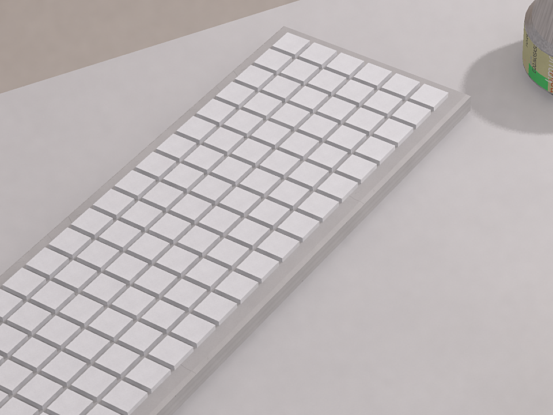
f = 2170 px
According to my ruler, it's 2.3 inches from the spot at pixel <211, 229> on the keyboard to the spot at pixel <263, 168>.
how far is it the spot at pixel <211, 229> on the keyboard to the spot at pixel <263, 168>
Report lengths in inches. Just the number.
2.3
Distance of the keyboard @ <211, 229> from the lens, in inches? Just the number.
46.4
